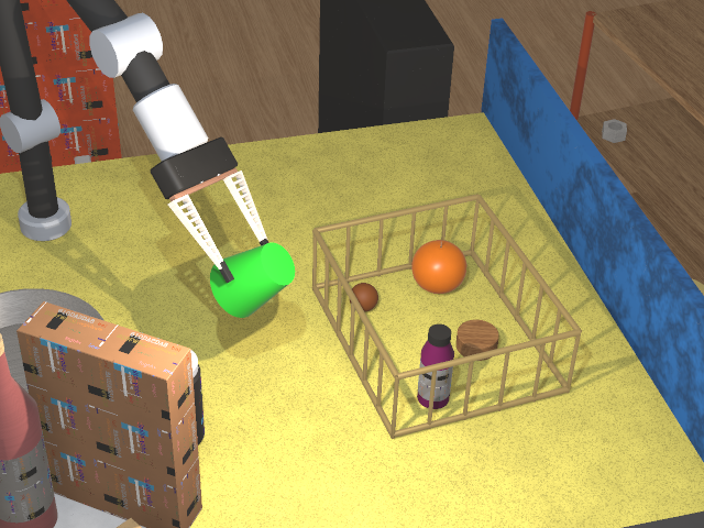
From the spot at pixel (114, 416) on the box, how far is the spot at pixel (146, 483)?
About 0.1 metres apart.
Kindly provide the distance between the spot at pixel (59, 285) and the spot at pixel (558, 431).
0.8 metres
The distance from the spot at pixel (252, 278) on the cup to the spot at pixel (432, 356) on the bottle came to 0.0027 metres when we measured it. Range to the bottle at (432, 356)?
1.6 metres from the camera.
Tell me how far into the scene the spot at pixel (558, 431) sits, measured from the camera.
Estimated at 1.7 metres.
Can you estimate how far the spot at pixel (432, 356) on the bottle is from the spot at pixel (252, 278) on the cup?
0.0027 metres can't be right. It looks like about 0.3 metres.
